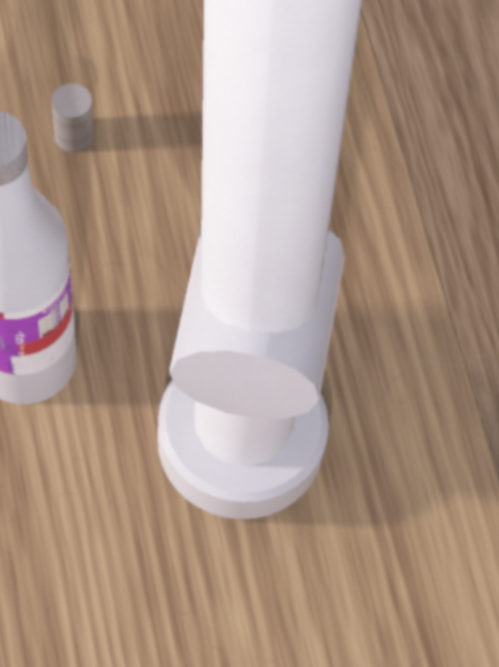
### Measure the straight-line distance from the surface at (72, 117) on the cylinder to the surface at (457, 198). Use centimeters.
115.3

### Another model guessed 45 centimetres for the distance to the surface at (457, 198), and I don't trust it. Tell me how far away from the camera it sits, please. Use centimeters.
211.2

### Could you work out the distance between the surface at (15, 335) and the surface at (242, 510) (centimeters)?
15.9

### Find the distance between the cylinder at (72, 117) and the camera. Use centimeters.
101.7

